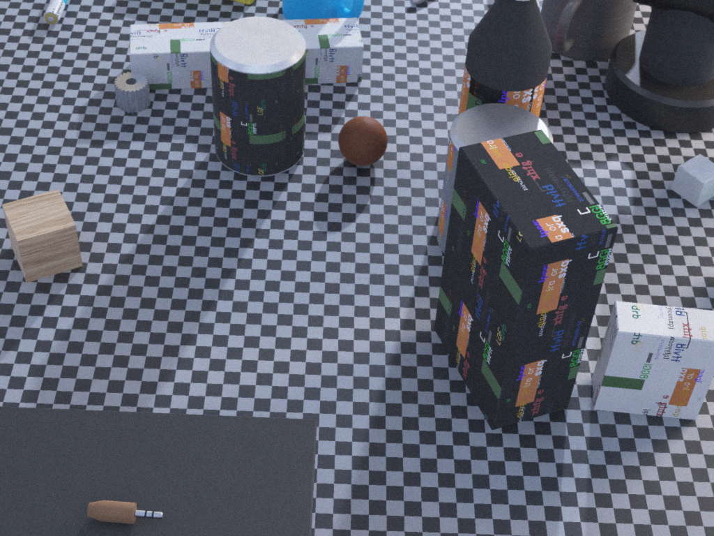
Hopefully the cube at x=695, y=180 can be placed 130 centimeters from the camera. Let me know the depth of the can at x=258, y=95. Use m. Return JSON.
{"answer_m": 0.888}
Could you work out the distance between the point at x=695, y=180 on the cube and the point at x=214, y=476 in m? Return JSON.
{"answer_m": 0.514}
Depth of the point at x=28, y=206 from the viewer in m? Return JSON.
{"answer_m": 0.852}
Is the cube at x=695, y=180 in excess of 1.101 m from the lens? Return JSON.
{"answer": false}
